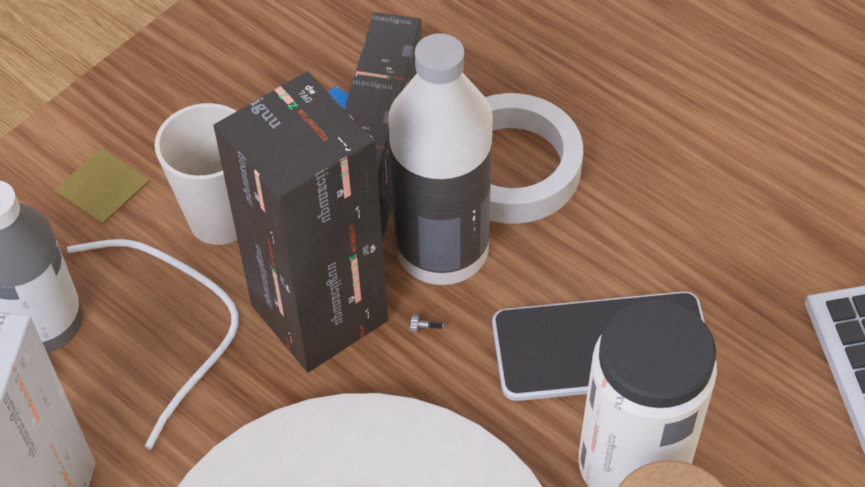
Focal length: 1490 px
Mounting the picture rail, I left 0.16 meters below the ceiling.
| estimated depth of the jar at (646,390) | 0.84 meters. |
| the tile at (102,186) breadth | 0.05 meters. |
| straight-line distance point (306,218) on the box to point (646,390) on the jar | 0.22 meters. |
